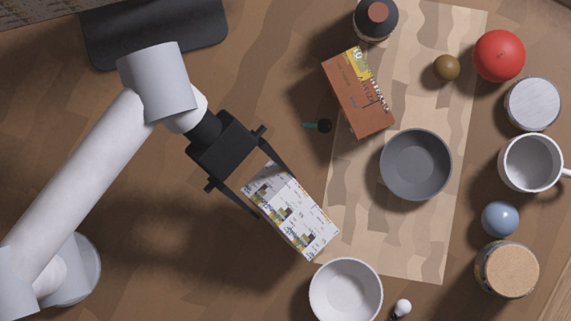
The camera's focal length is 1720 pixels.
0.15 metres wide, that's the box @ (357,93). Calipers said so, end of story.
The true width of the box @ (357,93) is 0.15 metres.
